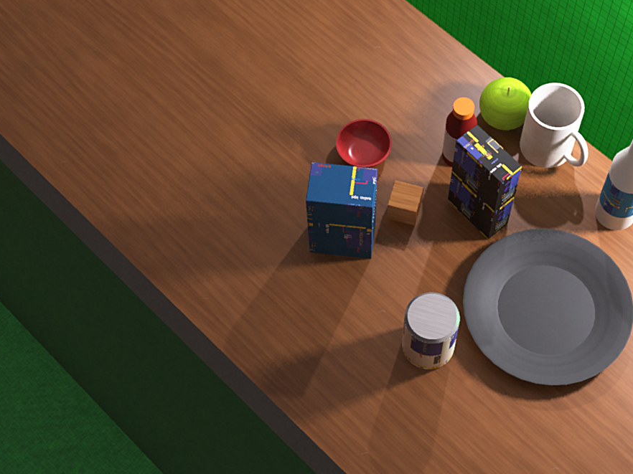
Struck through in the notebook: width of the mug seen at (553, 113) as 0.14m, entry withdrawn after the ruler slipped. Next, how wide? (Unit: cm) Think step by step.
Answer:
Depth ≈ 178.6 cm
Opposite edges: (523, 126), (579, 124)
Span in the image = sqrt((579 - 523)^2 + (126 - 124)^2) = 56 px
Focal length ≈ 1220 px
True span = depth * span in the image / focal length = 178.6 * 56 / 1220 = 8.2 cm
